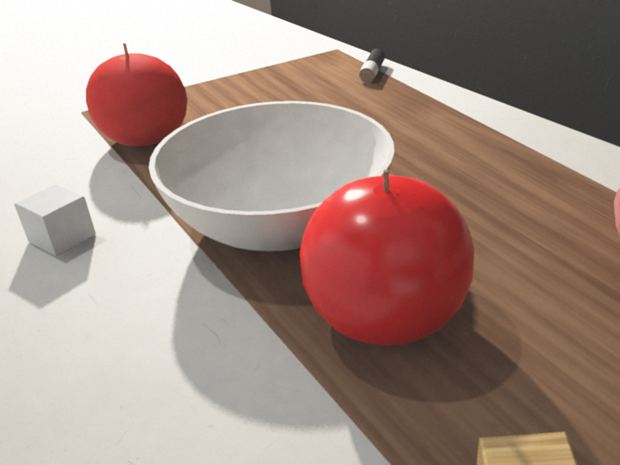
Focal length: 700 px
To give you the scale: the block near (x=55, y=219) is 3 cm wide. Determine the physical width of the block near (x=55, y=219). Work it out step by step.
Physical span = 3.0 cm, as given
There's nothing to calculate: the width is 3.0 cm.
